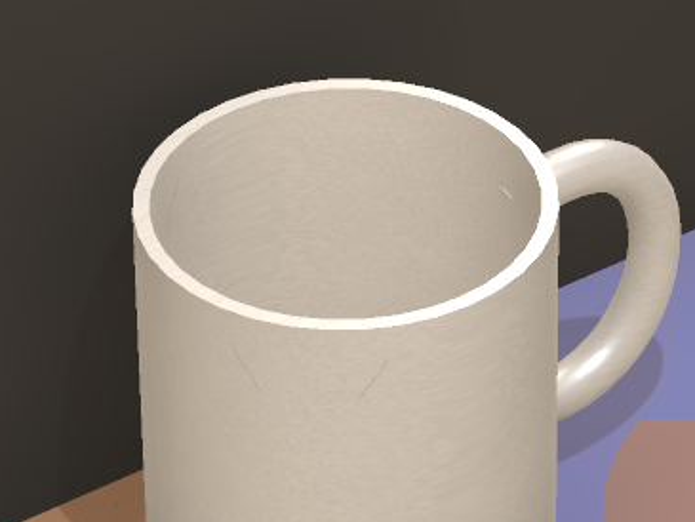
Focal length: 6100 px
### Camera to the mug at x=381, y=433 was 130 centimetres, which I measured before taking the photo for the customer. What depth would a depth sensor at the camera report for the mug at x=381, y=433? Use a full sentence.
Along the camera's viewing axis, the mug at x=381, y=433 is 130 centimetres out.

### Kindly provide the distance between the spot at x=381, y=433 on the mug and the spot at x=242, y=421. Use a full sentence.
The spot at x=381, y=433 on the mug and the spot at x=242, y=421 are 3 centimetres apart.

